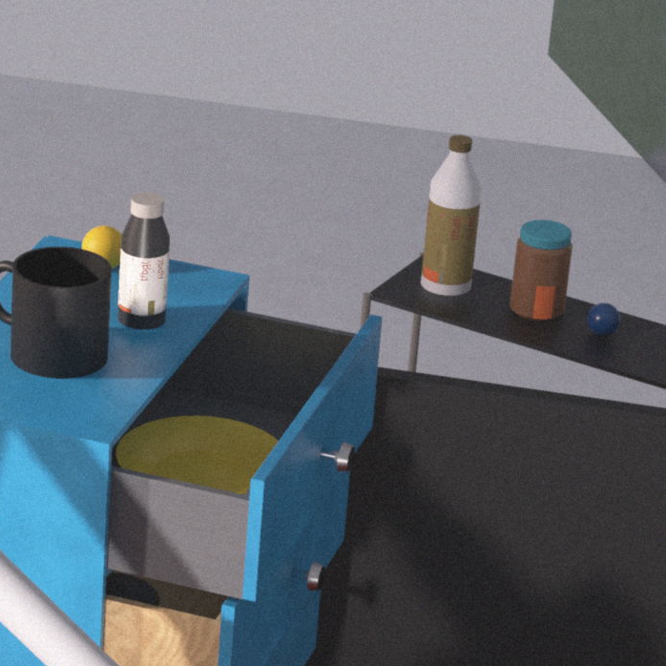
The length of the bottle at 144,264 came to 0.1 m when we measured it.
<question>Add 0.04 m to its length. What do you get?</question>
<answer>0.14 m</answer>
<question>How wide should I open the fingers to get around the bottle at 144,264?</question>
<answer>0.03 m</answer>
